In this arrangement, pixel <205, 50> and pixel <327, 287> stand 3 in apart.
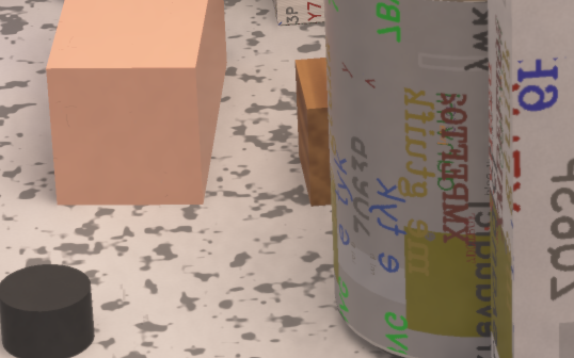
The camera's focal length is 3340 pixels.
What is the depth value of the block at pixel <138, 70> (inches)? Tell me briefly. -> It's 31 in away.
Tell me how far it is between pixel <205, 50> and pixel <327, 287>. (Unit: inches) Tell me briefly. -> That's given as 3 in.
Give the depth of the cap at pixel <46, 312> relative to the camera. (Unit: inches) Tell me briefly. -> 29 in.
